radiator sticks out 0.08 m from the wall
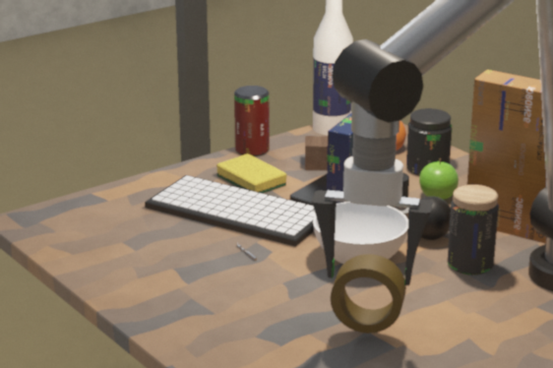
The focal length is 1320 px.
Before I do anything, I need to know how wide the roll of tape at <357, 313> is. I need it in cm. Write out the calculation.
Distance from the camera ≈ 187.9 cm
Edge pixels: (333, 285), (402, 302)
Apparent size = √((402 - 333)² + (302 - 285)²) = 71 px
Actual size = distance from the camera × apparent size / focal length = 187.9 × 71 / 1320 = 10.1 cm
